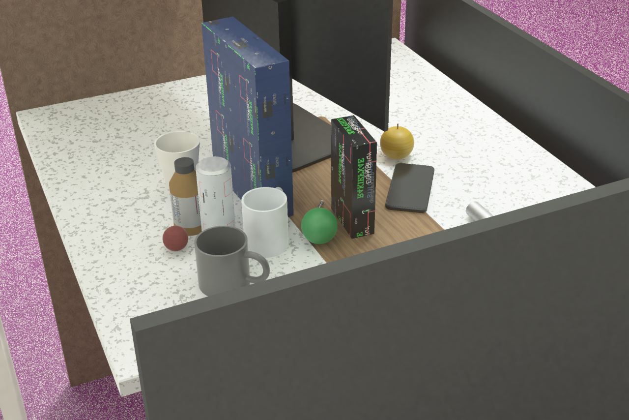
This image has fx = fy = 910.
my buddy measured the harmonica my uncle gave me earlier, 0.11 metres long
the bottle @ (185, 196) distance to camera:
1.41 metres
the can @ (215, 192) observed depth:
1.37 metres
